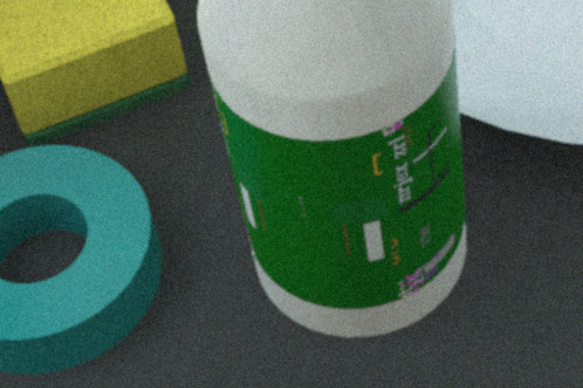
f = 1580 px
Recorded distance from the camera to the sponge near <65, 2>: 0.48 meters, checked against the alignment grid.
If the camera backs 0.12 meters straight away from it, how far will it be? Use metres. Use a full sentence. It works out to 0.6 meters.
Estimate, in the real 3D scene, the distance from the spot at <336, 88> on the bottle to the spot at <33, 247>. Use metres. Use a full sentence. Going straight from the spot at <336, 88> on the bottle to the spot at <33, 247> covers 0.148 meters.
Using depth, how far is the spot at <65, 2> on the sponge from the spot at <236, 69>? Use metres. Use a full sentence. In the real scene, the spot at <65, 2> on the sponge and the spot at <236, 69> are separated by 0.135 meters, point to point.
